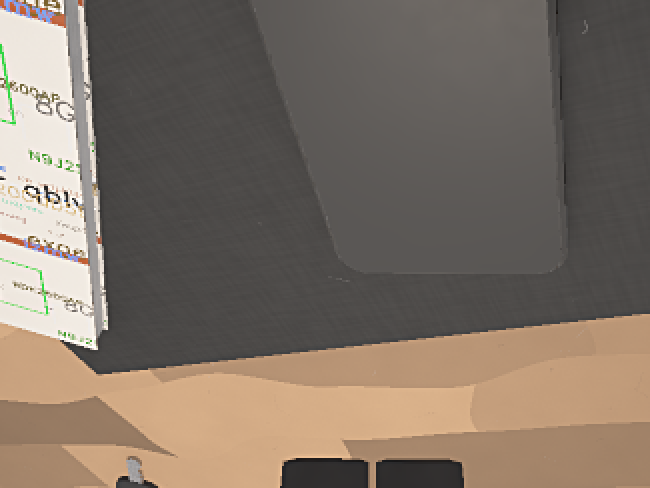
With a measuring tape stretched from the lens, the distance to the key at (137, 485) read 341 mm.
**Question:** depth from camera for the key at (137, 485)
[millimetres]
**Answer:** 341 mm.

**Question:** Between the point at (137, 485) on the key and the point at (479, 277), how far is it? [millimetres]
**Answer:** 213 mm.

